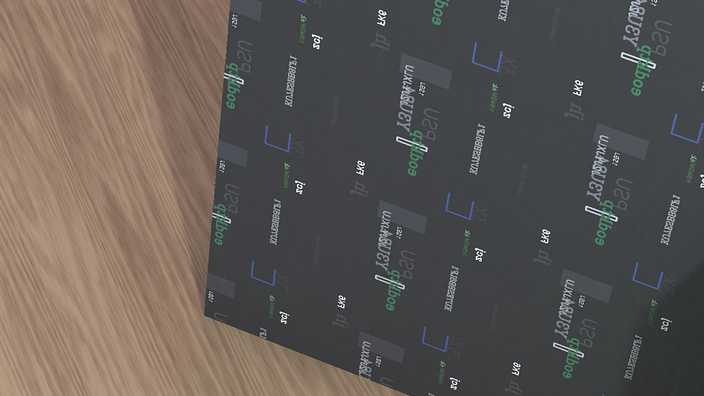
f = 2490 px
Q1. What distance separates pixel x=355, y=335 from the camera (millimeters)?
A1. 1020 mm

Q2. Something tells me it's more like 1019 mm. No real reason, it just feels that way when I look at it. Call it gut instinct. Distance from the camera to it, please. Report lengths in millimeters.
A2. 1020 mm

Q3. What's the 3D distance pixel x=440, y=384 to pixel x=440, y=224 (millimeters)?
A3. 89 mm

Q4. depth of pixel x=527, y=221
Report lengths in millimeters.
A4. 939 mm

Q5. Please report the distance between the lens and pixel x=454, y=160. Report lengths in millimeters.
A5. 934 mm

